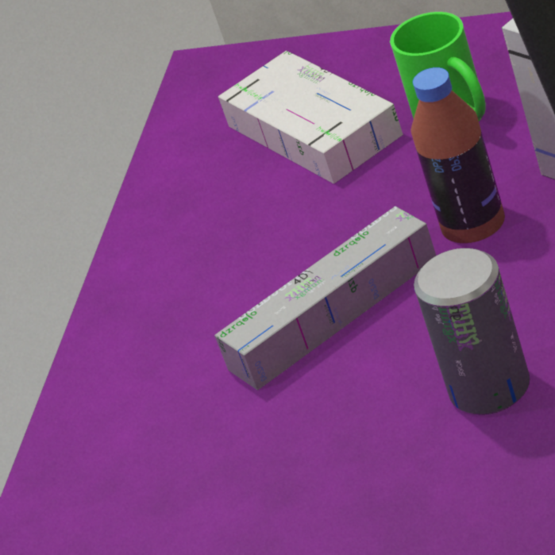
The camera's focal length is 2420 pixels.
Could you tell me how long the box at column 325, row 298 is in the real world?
The longest visible dimension of the box at column 325, row 298 is 0.2 m.
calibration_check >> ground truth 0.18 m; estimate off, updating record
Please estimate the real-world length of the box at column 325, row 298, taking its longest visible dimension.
The true length of the box at column 325, row 298, not its pixel size, is 0.18 m.
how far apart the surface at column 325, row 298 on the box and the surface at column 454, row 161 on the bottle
A straight line from the surface at column 325, row 298 on the box to the surface at column 454, row 161 on the bottle would be 0.14 m long.
